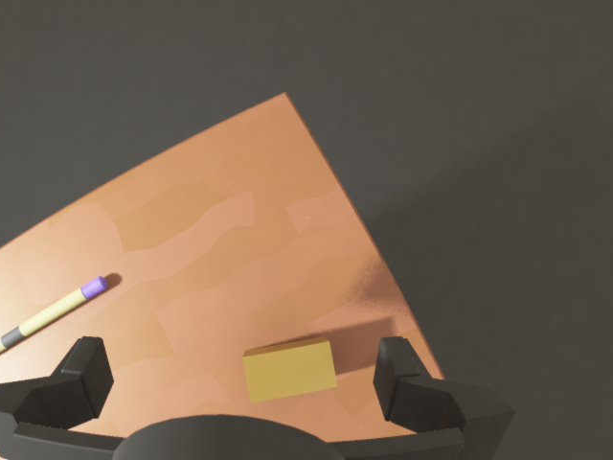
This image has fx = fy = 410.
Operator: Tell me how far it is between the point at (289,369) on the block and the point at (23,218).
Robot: 48 inches or so.
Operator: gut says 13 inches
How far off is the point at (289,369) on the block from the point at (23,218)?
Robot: Estimated: 48 inches.
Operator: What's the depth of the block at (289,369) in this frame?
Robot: Close to 7.6 inches.
